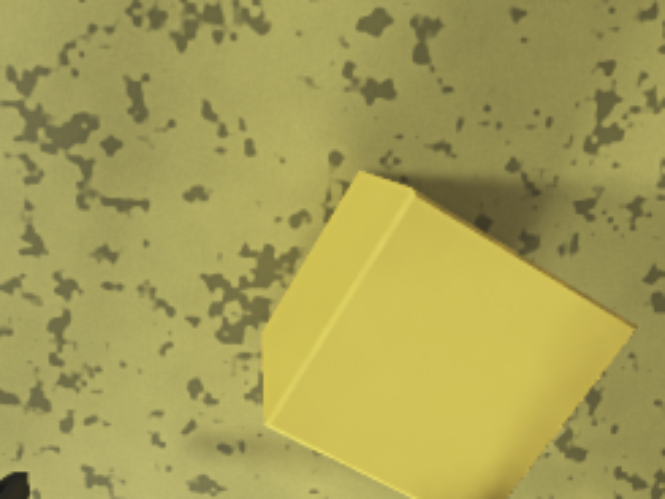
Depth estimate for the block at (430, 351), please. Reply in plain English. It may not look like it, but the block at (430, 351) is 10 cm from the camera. The depth of the block at (430, 351) is 10 cm.
